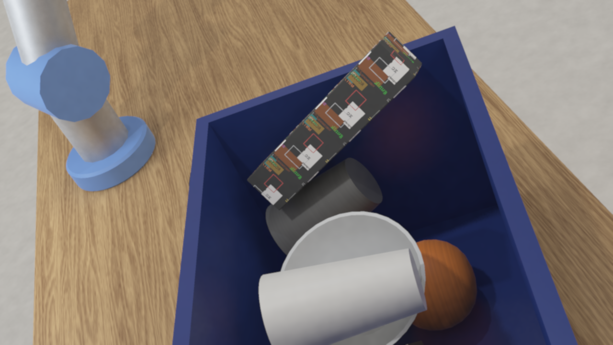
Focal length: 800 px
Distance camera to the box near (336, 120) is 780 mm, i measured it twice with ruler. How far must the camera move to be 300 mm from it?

480 mm

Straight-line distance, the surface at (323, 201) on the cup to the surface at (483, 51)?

2088 mm

